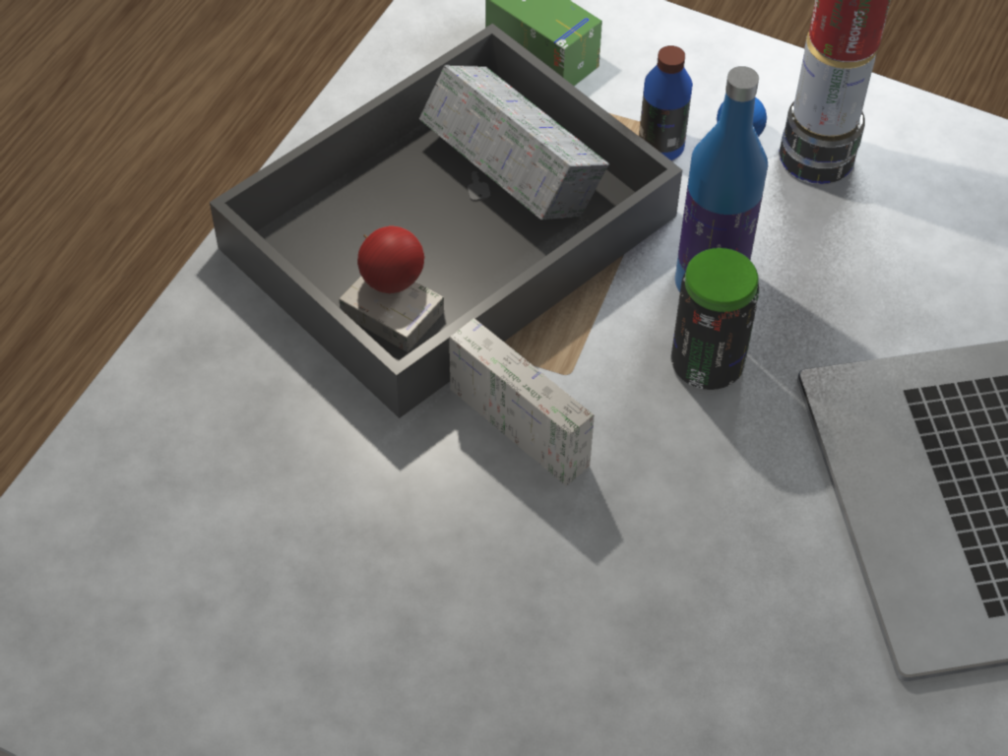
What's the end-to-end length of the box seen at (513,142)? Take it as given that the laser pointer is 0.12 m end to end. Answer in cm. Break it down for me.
Distance ≈ 196.2 cm
Edges: (437, 83), (588, 201)
Apparent size = √((588 - 437)² + (201 - 83)²) = 192 px
Focal length ≈ 1810 px
Real size = distance · apparent size / focal length = 196.2 · 192 / 1810 = 20.8 cm
